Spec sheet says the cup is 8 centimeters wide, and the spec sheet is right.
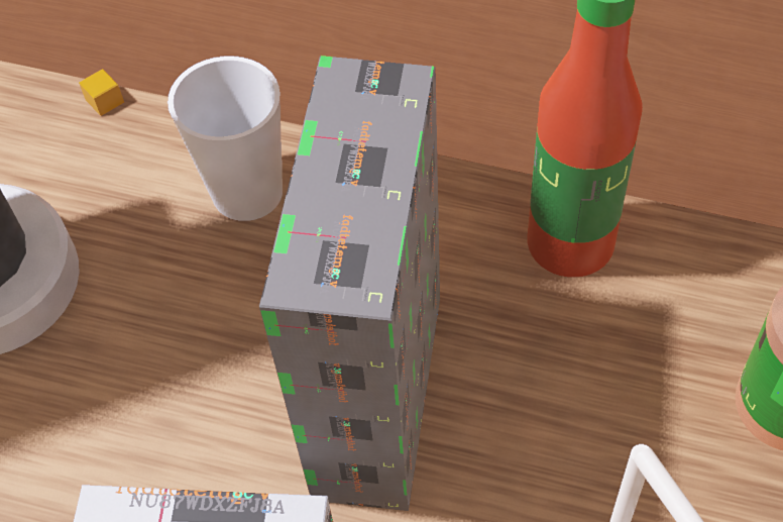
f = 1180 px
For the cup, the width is 8 centimeters.
